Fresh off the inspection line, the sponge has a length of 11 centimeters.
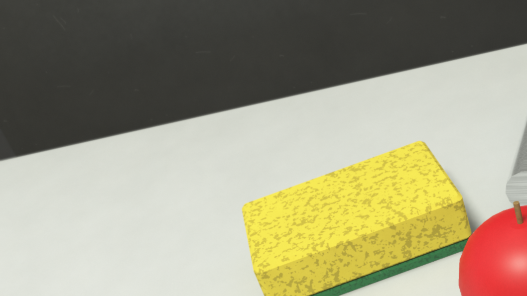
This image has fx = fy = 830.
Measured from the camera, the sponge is 41.9 centimeters away.
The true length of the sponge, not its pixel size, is 11 centimeters.
